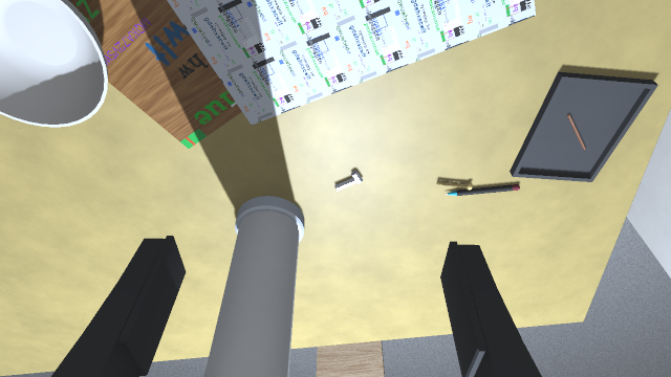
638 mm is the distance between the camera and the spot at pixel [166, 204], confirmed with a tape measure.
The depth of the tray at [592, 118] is 530 mm.
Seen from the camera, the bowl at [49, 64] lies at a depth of 477 mm.
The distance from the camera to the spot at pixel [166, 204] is 638 mm.
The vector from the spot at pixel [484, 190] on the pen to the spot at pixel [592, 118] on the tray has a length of 163 mm.
